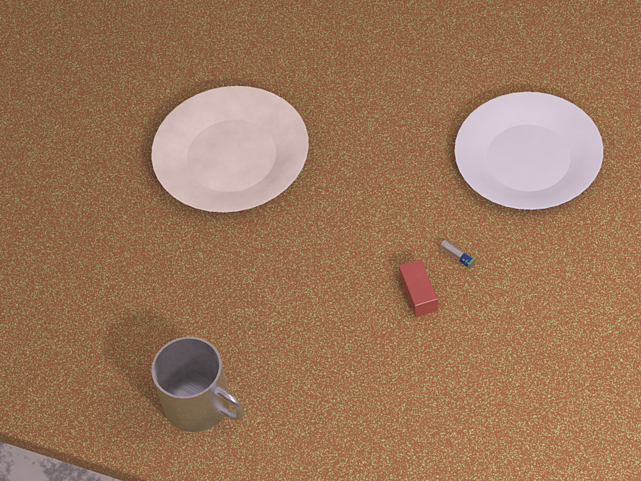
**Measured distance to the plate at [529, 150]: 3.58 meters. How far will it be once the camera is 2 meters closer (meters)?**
1.58 meters

